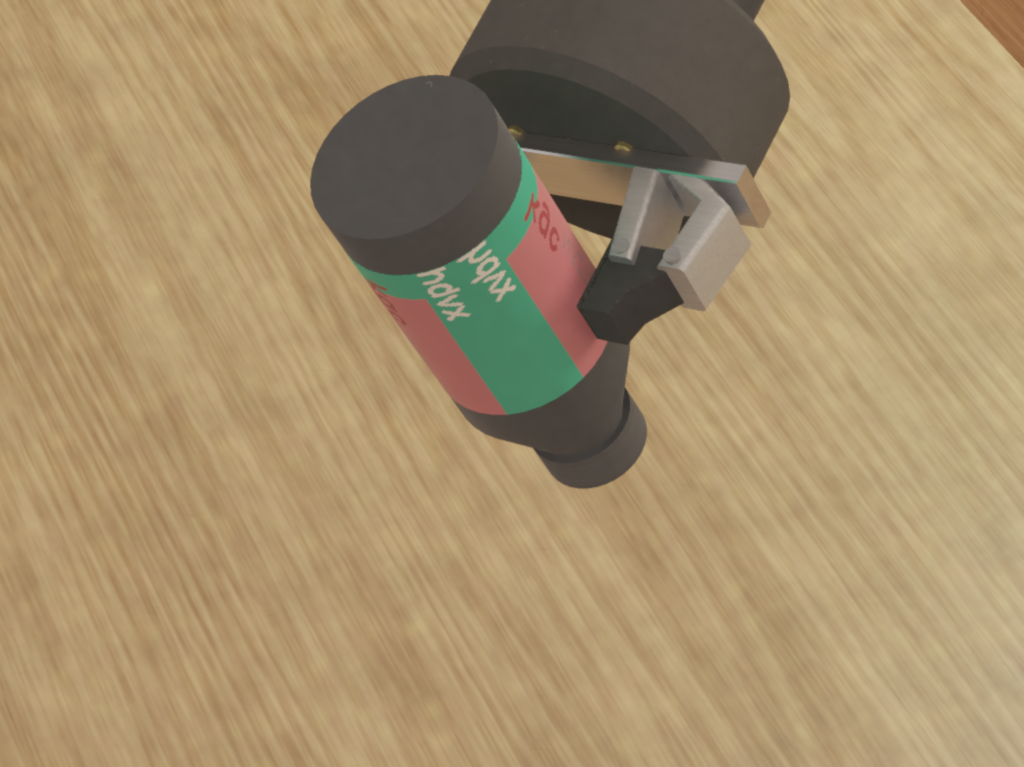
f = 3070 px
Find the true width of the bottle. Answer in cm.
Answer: 4.9
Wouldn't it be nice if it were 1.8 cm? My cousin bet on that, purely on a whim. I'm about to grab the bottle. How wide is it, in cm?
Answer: 4.9
